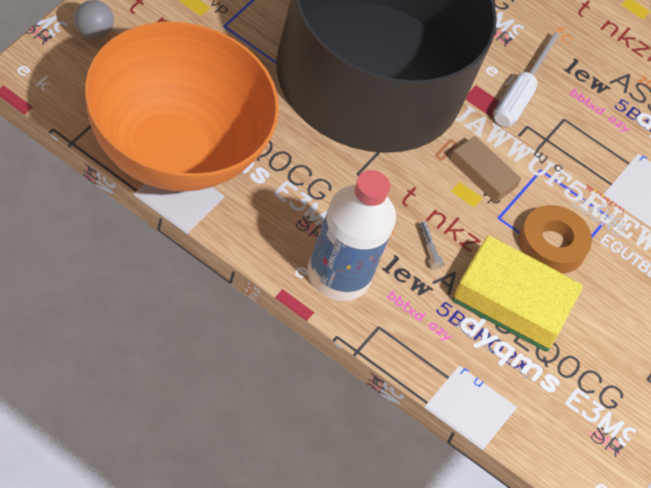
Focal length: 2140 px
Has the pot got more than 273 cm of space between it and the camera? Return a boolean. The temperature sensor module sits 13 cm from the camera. False
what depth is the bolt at 203 cm.
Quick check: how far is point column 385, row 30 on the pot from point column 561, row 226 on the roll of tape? 28 cm.
